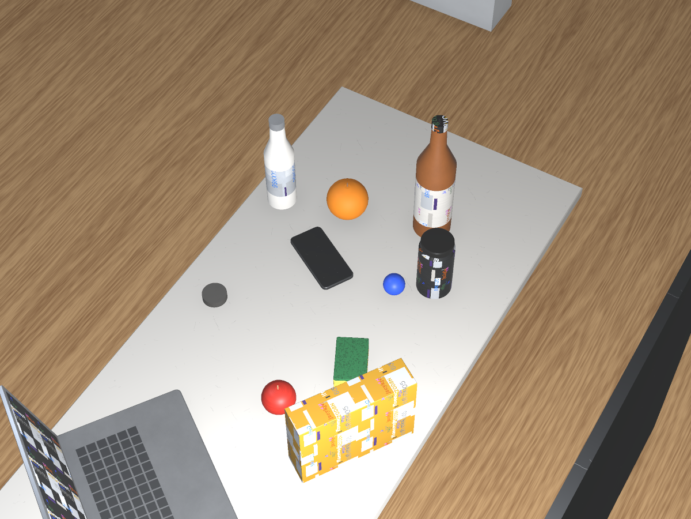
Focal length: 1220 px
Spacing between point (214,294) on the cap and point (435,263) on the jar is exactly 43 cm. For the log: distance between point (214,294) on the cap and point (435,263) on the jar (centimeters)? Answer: Straight line: 43 cm.
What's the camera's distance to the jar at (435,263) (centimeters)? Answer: The camera is 225 cm from the jar at (435,263).
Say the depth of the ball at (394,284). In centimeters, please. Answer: That's 232 cm.
